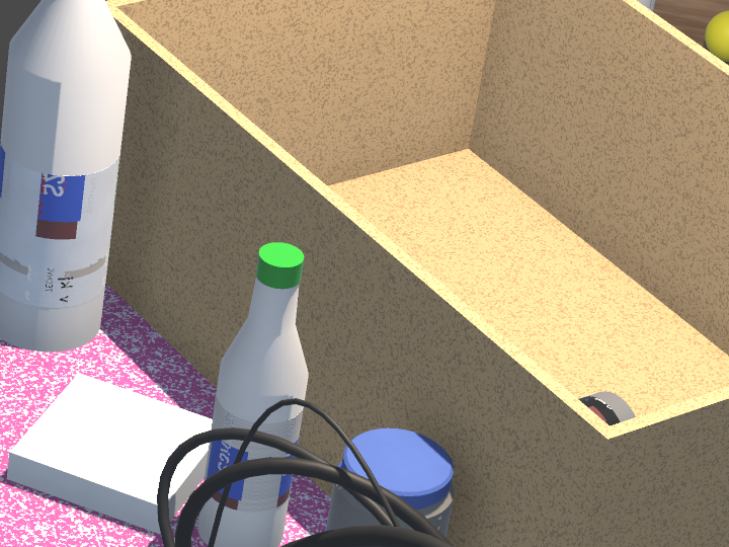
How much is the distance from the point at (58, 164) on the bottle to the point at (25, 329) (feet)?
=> Roughly 0.5 feet.
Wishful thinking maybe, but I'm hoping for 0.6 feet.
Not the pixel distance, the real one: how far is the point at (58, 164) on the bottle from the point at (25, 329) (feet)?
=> Roughly 0.5 feet.
